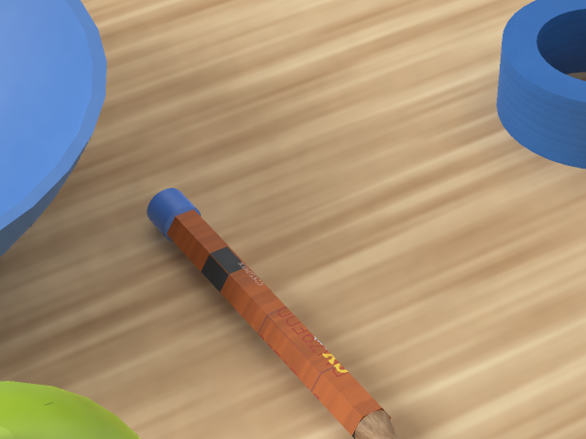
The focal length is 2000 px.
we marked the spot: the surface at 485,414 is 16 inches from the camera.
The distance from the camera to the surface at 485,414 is 16 inches.
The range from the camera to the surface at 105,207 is 18 inches.
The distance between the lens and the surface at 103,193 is 18.2 inches.
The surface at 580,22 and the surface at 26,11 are 5.3 inches apart.
